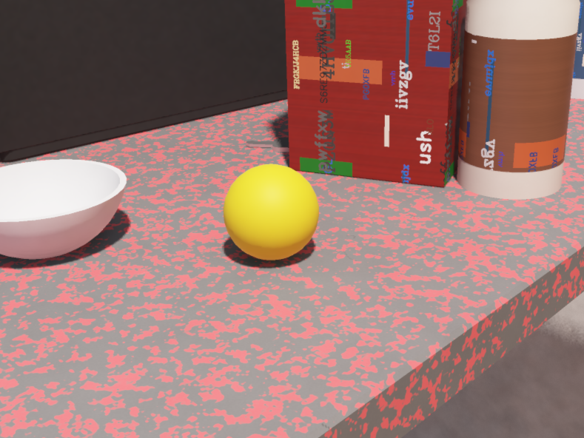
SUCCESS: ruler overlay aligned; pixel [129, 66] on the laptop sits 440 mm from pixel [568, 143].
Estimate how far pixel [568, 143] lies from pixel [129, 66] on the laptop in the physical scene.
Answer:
440 mm
